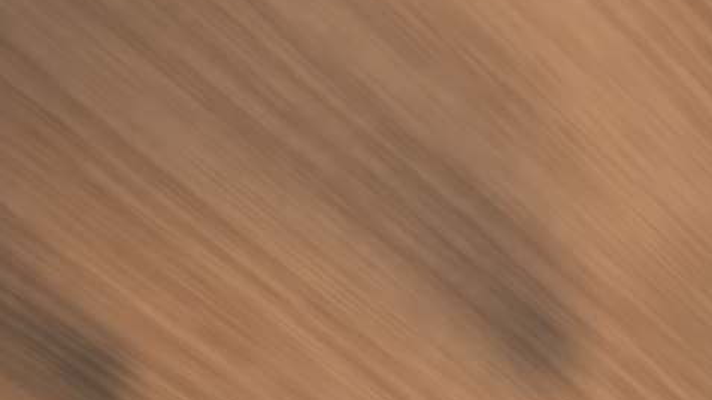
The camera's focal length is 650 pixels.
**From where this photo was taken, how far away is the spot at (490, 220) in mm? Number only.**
142

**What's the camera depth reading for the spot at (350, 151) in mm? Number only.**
137

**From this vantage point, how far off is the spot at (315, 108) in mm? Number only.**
134

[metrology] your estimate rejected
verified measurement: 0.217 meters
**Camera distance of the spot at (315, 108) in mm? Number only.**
217

